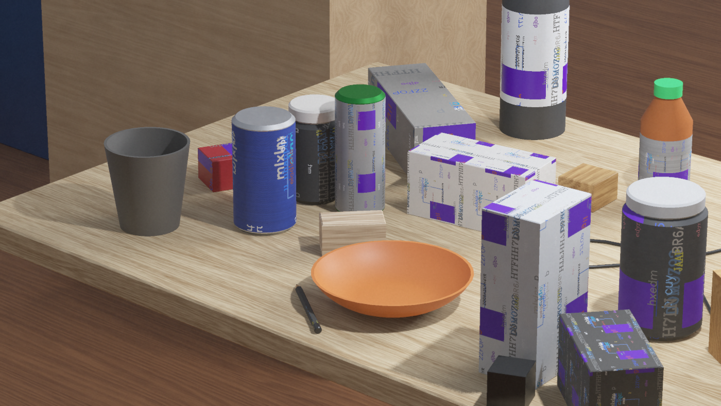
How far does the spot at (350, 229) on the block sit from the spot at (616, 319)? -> Approx. 39 cm
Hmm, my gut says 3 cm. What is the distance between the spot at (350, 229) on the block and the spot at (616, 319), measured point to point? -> Approx. 39 cm
